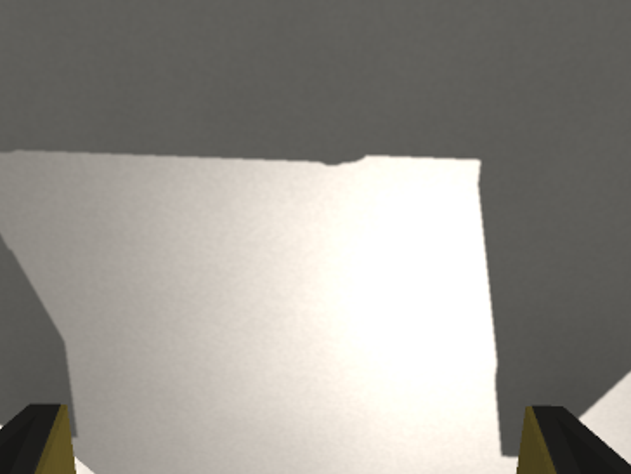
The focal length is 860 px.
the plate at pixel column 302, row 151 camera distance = 11 cm
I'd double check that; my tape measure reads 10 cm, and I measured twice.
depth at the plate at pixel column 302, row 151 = 10 cm
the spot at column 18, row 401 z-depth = 12 cm
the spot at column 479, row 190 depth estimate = 10 cm
